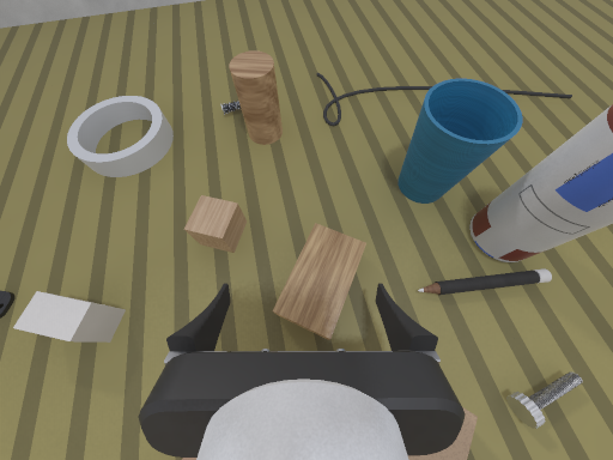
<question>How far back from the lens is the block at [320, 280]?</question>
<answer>188 millimeters</answer>
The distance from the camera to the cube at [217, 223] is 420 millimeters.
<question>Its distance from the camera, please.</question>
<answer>420 millimeters</answer>
